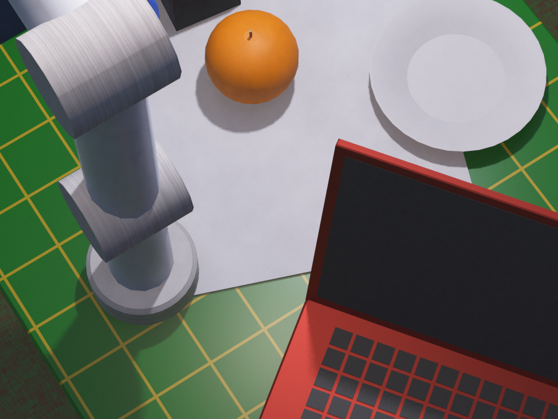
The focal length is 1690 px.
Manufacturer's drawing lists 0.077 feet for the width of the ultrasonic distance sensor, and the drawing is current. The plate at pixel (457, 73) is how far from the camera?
5 feet
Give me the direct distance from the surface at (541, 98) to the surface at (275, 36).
0.8 feet
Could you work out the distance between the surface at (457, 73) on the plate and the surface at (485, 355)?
0.9 feet
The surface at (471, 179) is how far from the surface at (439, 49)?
0.4 feet
